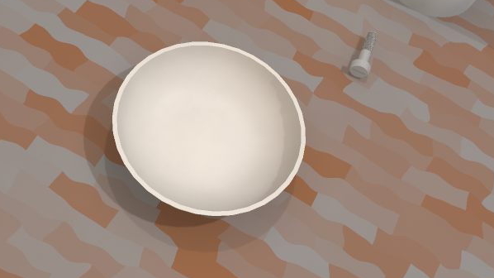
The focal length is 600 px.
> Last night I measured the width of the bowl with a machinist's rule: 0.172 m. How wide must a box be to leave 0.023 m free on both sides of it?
Going by the figure you gave, it's 0.218 m.
